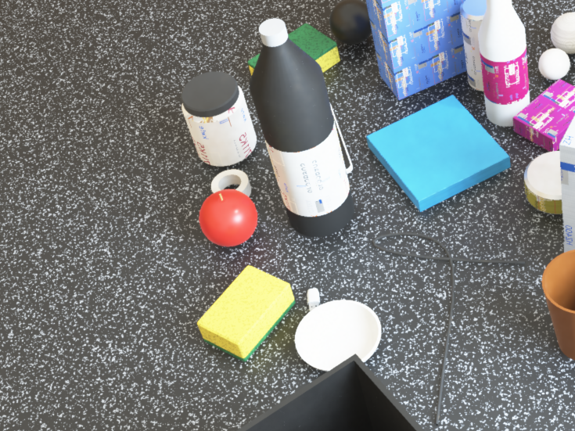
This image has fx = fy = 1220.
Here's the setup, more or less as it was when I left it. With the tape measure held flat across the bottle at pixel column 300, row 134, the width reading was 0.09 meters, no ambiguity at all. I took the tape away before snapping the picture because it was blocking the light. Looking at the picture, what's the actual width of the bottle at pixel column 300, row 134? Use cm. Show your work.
Actual span ≈ 9.0 cm (your figure)
There's nothing to calculate: the width is 9.0 cm.
